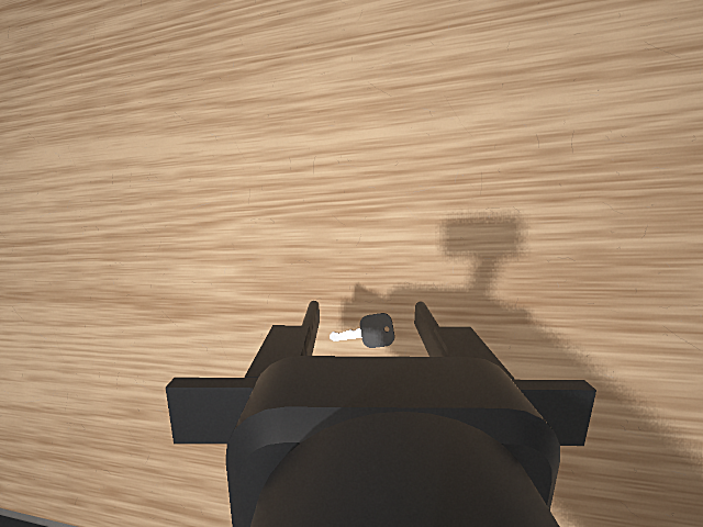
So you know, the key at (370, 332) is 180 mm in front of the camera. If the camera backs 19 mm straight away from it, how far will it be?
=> That comes to 199 mm.
